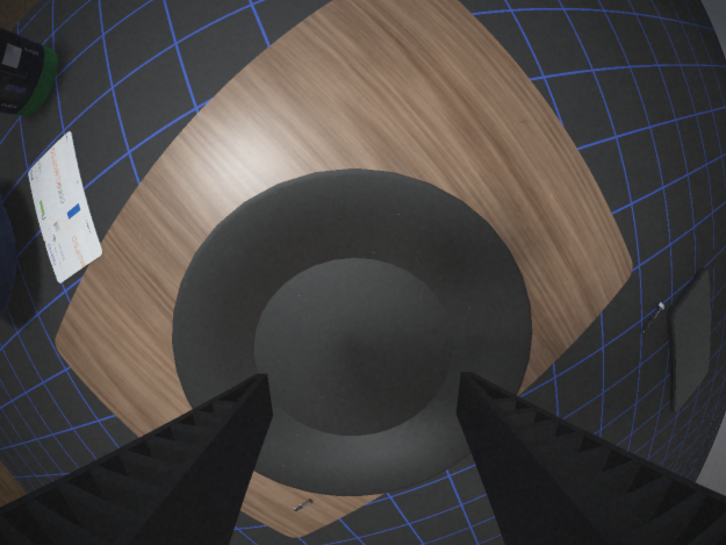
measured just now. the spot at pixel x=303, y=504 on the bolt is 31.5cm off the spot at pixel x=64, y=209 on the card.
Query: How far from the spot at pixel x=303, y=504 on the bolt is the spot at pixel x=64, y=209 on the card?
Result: It's 31.5cm, as stated.
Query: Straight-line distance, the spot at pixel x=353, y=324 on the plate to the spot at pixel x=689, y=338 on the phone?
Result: I get 38.2cm.
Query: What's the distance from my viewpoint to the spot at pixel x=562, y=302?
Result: 21cm from the camera.
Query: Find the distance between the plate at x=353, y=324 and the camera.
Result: 19.6cm.
